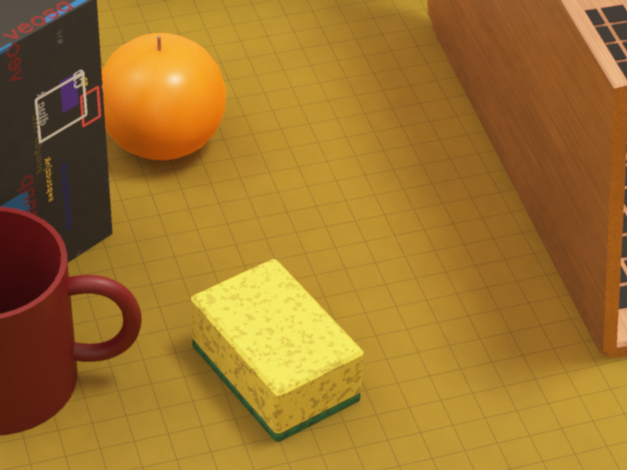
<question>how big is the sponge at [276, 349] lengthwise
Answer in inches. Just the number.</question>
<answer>3.7</answer>
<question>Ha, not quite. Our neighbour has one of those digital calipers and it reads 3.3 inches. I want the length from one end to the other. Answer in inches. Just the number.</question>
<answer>3.3</answer>
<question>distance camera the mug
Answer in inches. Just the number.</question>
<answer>34</answer>
